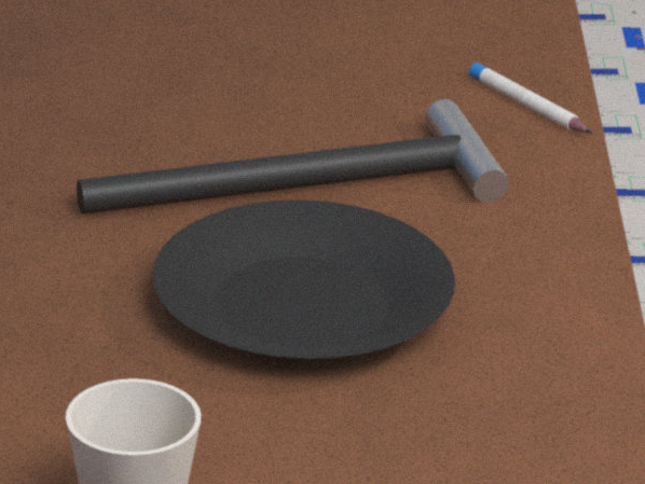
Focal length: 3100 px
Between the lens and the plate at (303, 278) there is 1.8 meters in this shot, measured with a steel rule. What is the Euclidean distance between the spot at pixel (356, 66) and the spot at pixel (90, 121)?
0.19 meters

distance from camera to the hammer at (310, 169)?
1.88 meters

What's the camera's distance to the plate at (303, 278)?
1.8 meters

